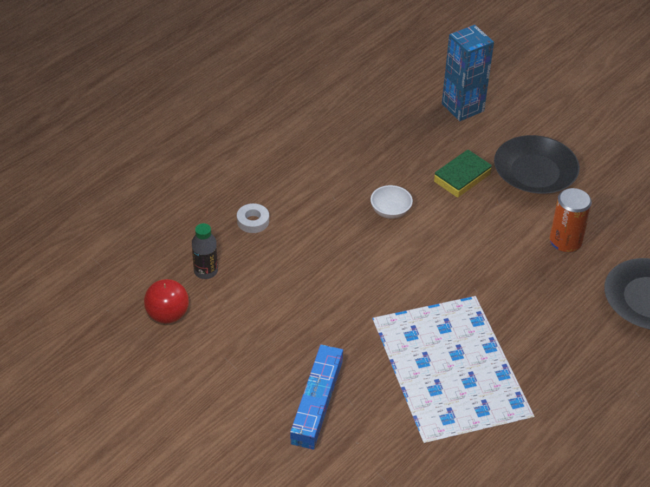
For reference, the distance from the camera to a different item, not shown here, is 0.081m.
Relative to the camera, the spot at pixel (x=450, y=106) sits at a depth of 2.92m.
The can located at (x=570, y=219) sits 2.57m from the camera.
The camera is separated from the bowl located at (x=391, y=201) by 2.72m.
